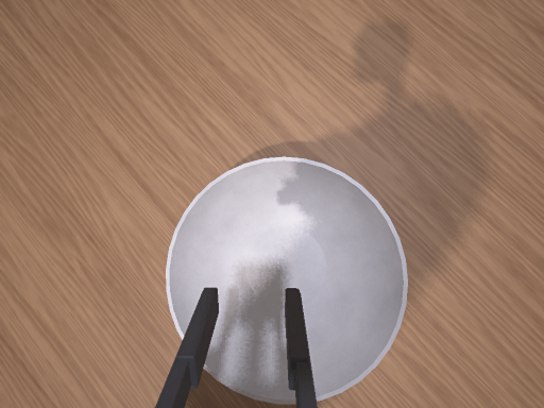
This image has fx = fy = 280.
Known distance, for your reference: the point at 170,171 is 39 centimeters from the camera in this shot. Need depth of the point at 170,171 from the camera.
39 centimeters
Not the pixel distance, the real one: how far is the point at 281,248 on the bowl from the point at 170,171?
about 18.9 centimeters
